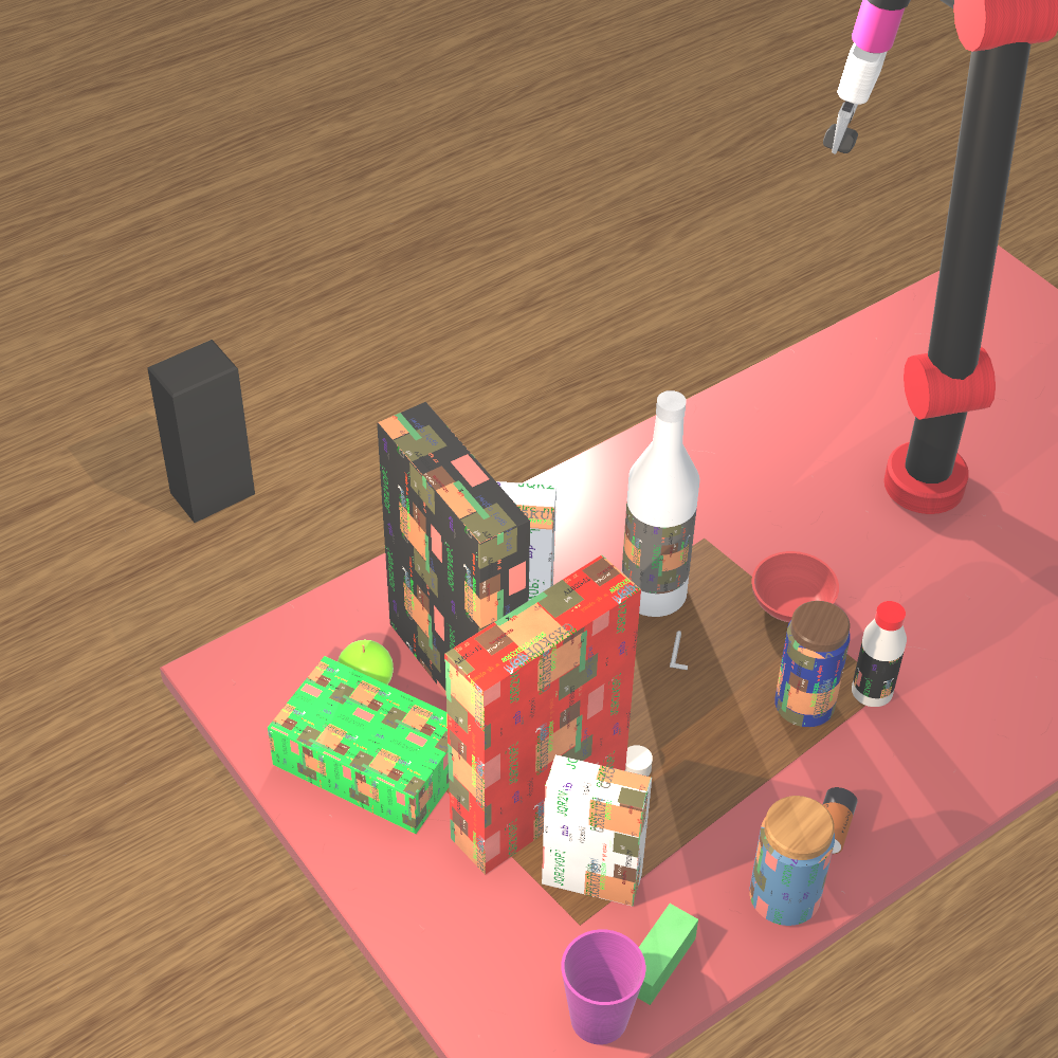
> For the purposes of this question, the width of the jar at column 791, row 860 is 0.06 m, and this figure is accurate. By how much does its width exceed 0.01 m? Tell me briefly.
That comes to 0.05 m.
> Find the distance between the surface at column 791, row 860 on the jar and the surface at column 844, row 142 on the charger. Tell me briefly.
Straight line: 0.85 m.
